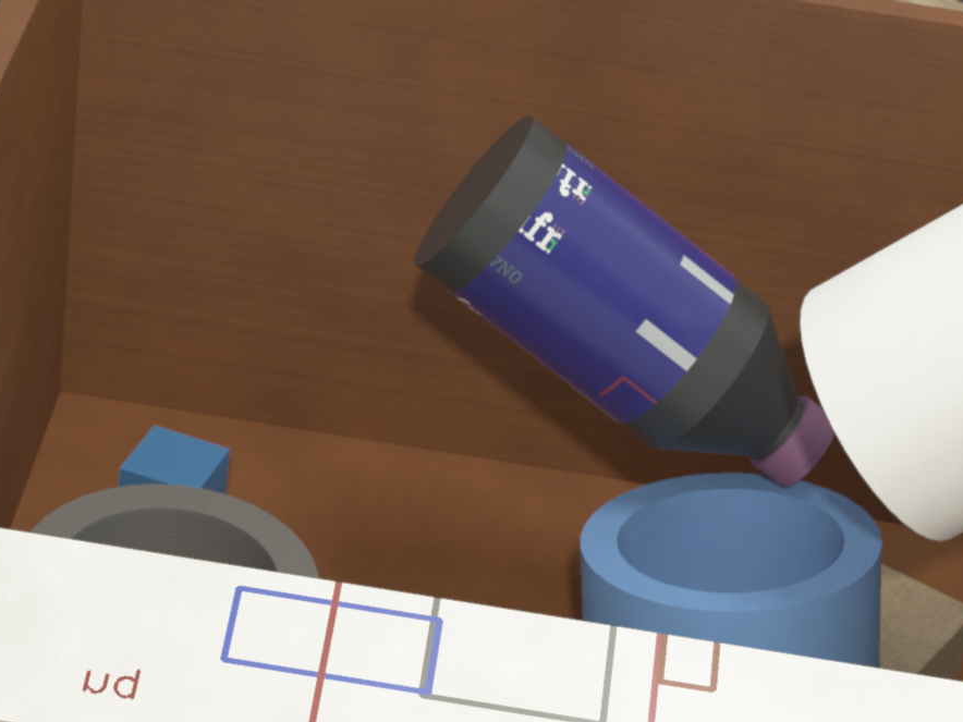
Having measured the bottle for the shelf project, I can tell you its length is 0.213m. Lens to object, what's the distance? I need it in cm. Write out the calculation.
True size ≈ 21.3 cm (as stated)
Endpoints: (461, 180), (817, 460)
Size in pixels = √((817 - 461)² + (460 - 180)²) = 453 px
Focal length ≈ 2960 px
Distance = focal length × true size / size in pixels = 2960 × 21.3 / 453 = 139.2 cm
